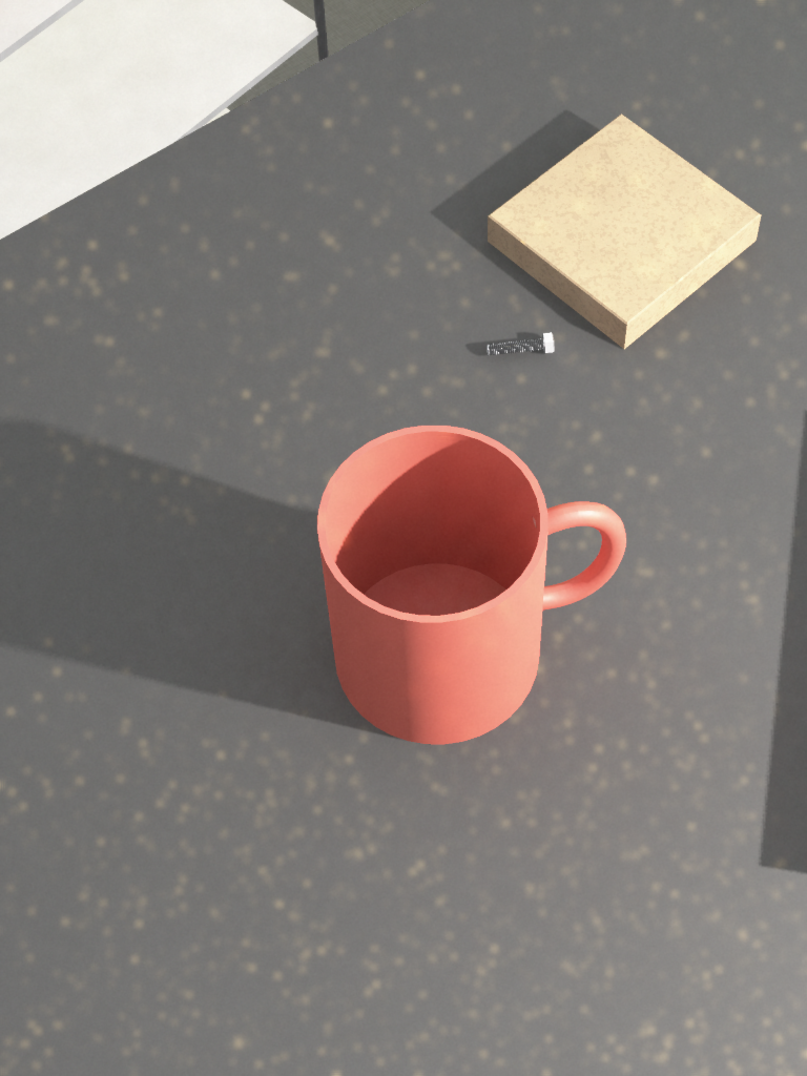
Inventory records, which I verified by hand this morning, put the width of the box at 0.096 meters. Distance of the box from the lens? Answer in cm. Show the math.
True span = 9.6 cm (your figure)
Opposite edges: (549, 169), (698, 287)
Apparent span = sqrt((698 - 549)**2 + (287 - 169)**2) = 190 px
Focal length ~ 1900 px
Depth = focal length * true span / apparent span = 1900 * 9.6 / 190 = 96.0 cm
